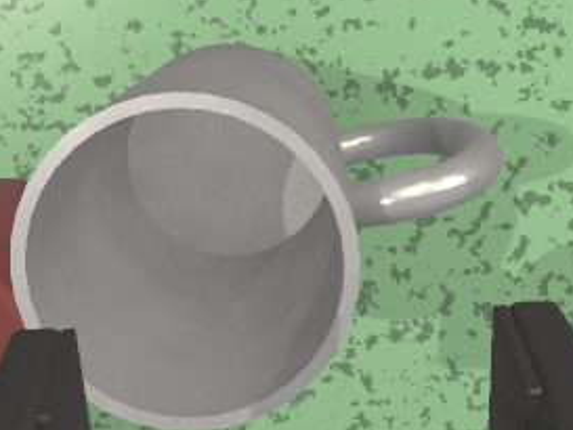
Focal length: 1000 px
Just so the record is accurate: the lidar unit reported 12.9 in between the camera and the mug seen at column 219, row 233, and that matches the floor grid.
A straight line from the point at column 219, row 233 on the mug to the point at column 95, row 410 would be 3.1 in long.
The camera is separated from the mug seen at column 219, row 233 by 12.9 in.
